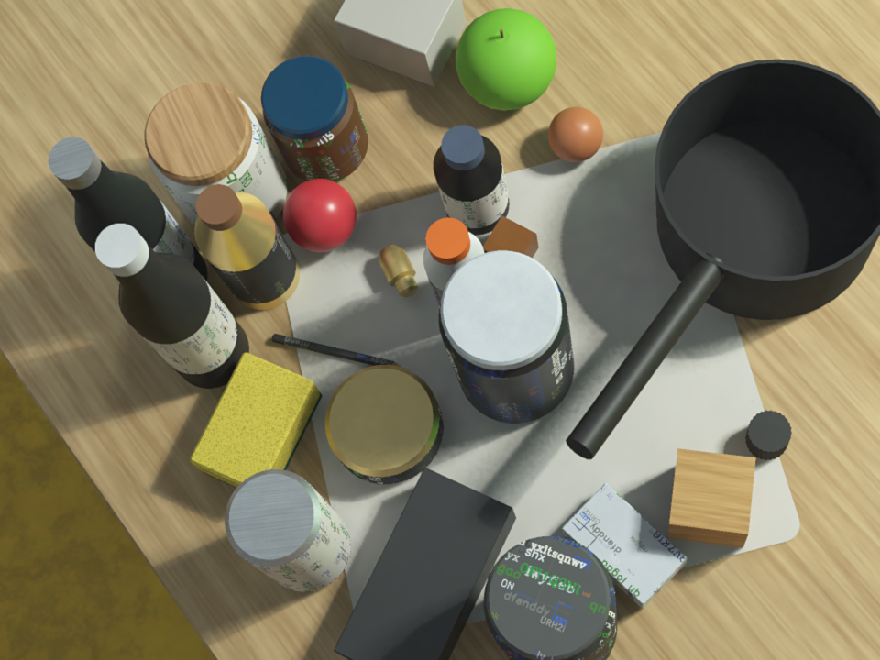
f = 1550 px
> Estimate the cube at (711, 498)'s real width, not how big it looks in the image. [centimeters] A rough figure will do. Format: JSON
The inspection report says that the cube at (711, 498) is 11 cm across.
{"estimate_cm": 11}
